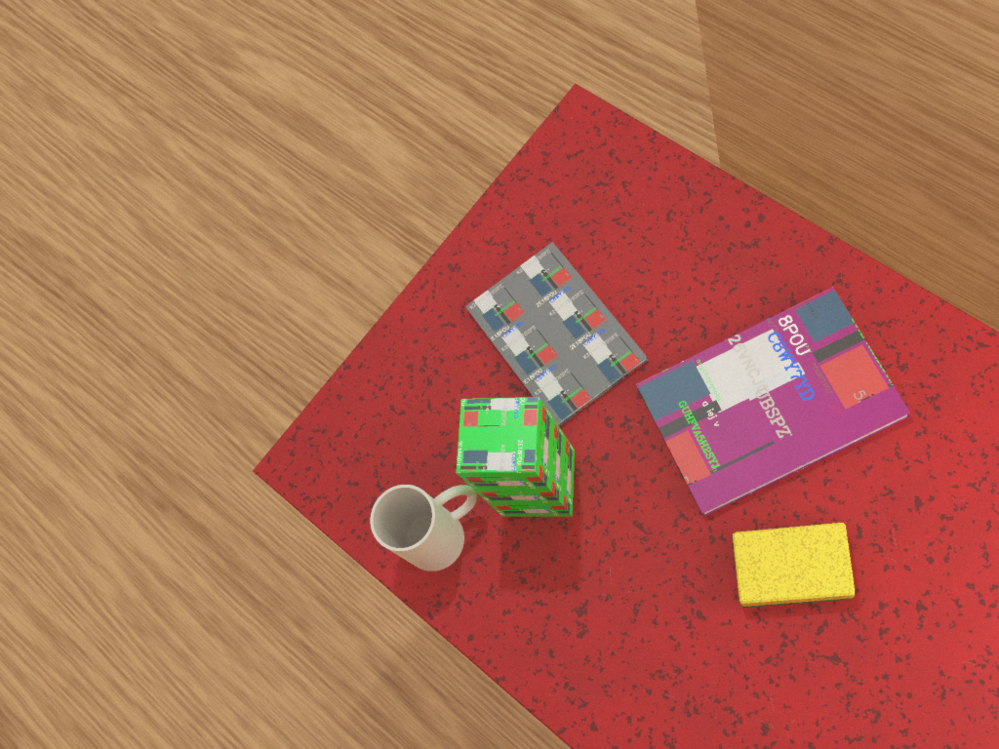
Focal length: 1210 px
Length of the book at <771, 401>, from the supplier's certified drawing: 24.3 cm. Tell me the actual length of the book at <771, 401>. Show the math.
Real size: about 24.3 cm (as stated)
No estimate is needed, so the answer is 24.3 cm.
